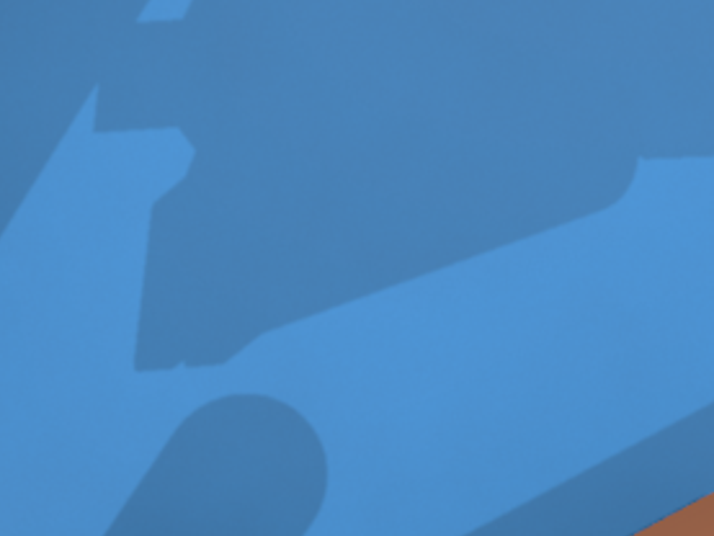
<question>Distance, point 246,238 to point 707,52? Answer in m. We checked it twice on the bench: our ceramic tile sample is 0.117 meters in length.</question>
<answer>0.079 meters</answer>
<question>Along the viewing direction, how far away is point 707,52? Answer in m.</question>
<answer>0.181 meters</answer>
